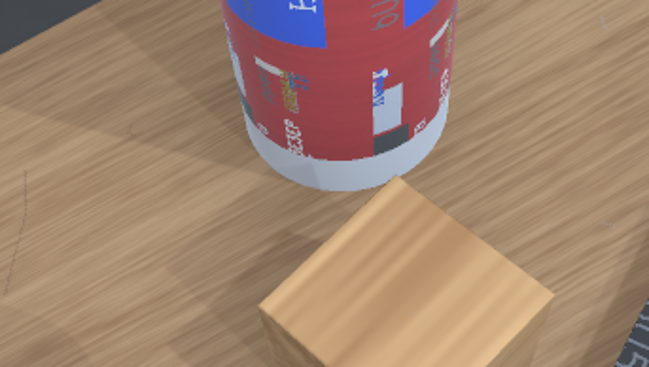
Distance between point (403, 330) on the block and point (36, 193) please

Roughly 11.9 centimetres in a straight line.

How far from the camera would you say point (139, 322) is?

Close to 25.6 centimetres.

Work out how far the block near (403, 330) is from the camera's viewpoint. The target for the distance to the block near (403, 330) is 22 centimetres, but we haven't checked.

About 20.7 centimetres from the camera.

